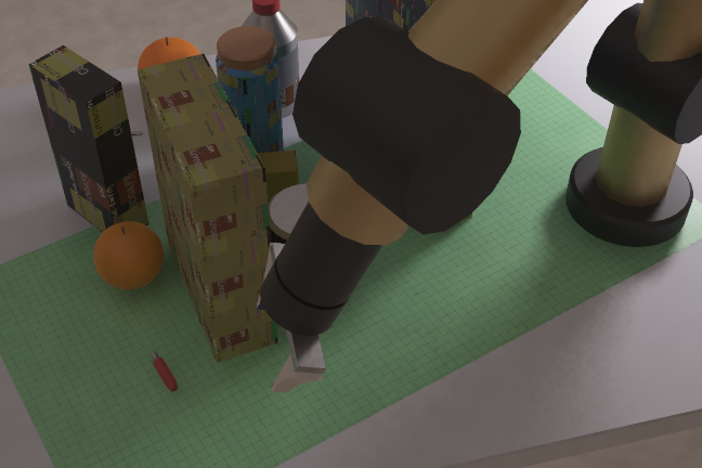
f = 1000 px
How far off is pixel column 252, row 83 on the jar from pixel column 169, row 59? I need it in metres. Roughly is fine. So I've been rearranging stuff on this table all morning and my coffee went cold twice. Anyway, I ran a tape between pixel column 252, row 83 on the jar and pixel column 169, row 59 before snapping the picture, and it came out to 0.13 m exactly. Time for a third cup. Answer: 0.13 m
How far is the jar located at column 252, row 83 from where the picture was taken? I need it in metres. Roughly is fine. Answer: 0.76 m
